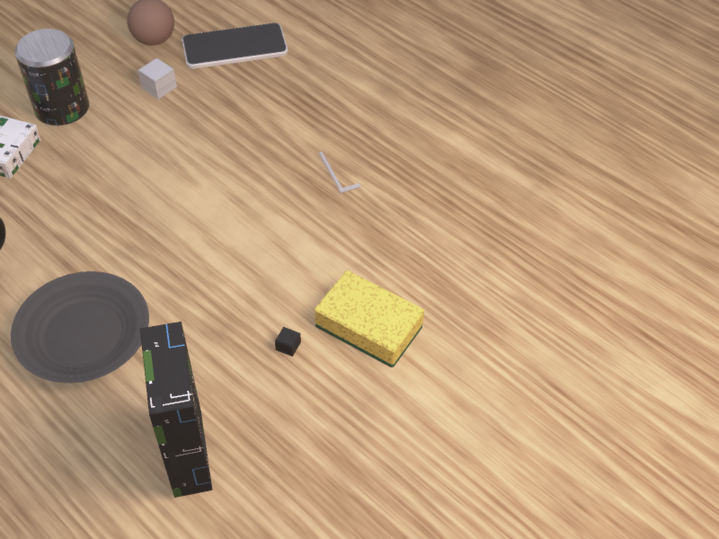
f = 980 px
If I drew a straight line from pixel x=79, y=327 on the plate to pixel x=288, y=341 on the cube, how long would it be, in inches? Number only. 9.5
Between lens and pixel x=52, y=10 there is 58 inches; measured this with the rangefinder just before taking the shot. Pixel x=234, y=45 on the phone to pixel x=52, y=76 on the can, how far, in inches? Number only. 11
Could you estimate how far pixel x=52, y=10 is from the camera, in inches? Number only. 58
